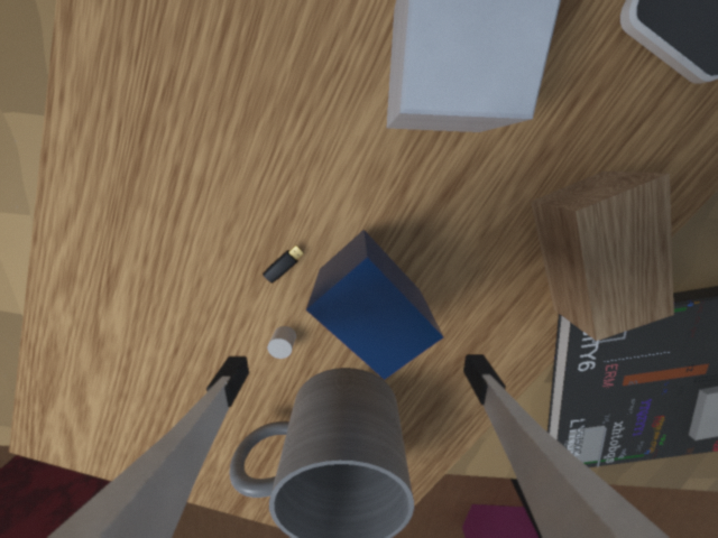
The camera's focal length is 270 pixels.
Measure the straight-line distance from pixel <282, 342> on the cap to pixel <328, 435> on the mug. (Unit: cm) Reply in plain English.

The straight-line distance between pixel <282, 342> on the cap and pixel <328, 435> on the mug is 7 centimetres.

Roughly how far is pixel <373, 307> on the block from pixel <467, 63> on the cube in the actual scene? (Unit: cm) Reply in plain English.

In the real scene, pixel <373, 307> on the block and pixel <467, 63> on the cube are separated by 11 centimetres, point to point.

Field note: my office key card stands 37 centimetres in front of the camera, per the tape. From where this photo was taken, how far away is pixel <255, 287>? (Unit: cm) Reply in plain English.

The range from the camera to pixel <255, 287> is 20 centimetres.

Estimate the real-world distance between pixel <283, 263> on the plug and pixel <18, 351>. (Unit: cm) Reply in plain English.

Measured point to point, pixel <283, 263> on the plug and pixel <18, 351> are 23 centimetres apart.

